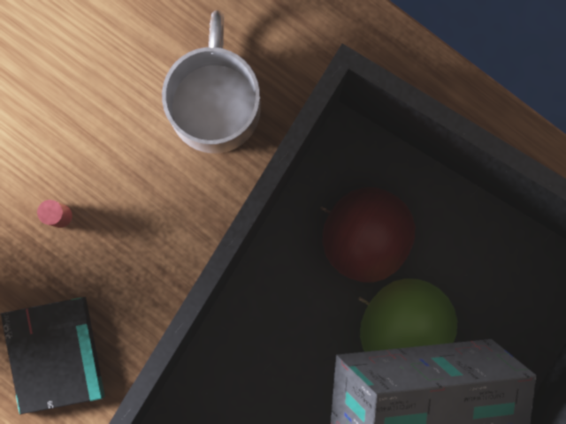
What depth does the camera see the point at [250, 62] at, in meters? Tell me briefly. Somewhere near 1.5m.
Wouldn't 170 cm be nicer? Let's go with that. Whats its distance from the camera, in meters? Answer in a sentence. The point at [250, 62] sits about 1.5m away.
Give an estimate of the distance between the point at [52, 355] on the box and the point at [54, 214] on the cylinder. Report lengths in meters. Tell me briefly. About 0.12m apart.
